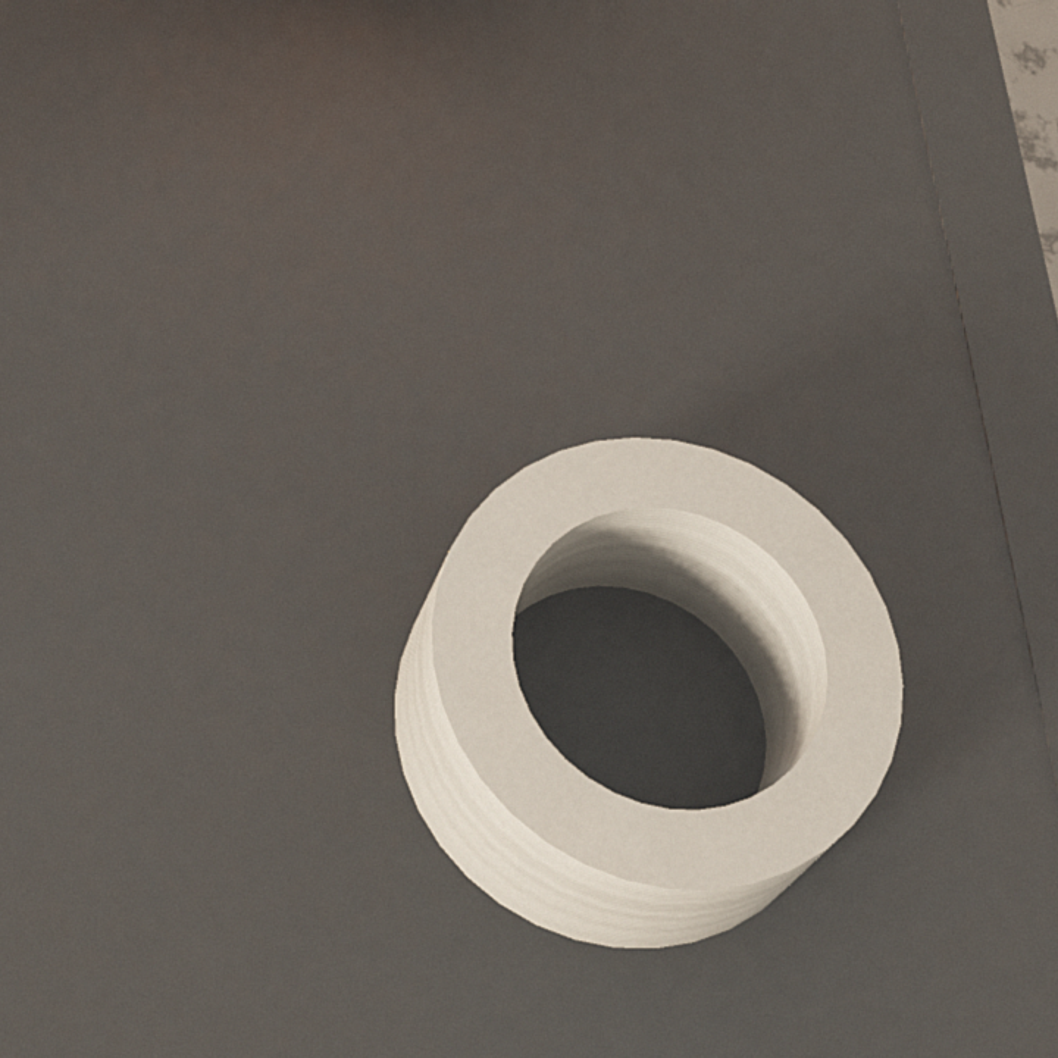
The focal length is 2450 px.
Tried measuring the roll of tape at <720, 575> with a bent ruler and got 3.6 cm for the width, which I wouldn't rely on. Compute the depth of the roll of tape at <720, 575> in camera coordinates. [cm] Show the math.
Physical size ≈ 5.1 cm
Edges: (461, 869), (819, 511)
Size in the image = sqrt((819 - 461)^2 + (869 - 511)^2) = 506 px
Distance = focal length * physical size / size in the image = 2450 * 5.1 / 506 = 24.7 cm
